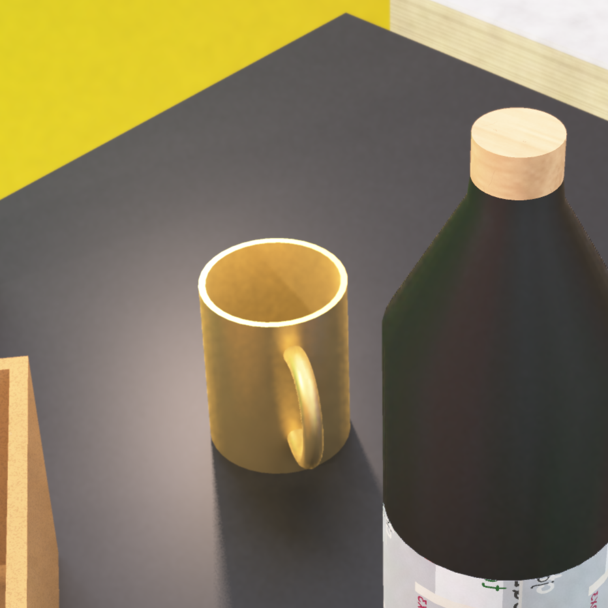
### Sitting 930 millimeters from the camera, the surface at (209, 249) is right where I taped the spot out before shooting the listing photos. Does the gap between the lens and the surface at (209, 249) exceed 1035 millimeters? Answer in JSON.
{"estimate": false}

